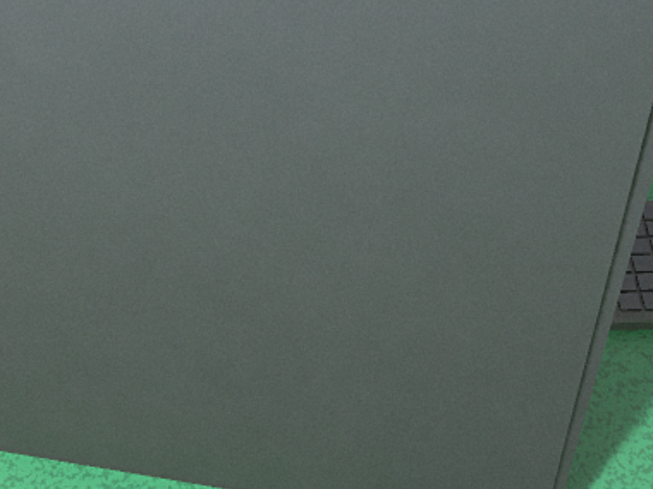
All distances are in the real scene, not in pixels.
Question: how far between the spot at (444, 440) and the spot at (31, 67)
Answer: About 0.315 m

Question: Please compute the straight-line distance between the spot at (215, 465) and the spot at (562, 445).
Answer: About 0.245 m

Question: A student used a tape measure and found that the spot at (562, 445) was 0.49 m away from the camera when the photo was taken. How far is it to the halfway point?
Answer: 0.245 m

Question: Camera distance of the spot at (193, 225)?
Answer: About 0.403 m

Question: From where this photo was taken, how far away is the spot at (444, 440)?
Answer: About 0.513 m

